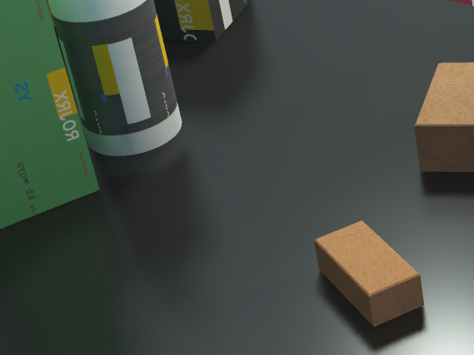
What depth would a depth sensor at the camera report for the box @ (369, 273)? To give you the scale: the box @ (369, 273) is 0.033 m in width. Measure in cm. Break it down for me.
True size = 3.3 cm, as given
Edge pixels: (345, 295), (393, 250)
Size in the image = √((393 − 345)² + (295 − 250)²) = 66 px
Focal length ≈ 1310 px
Distance = focal length × true size ÷ size in the image = 1310 × 3.3 ÷ 66 = 65.5 cm
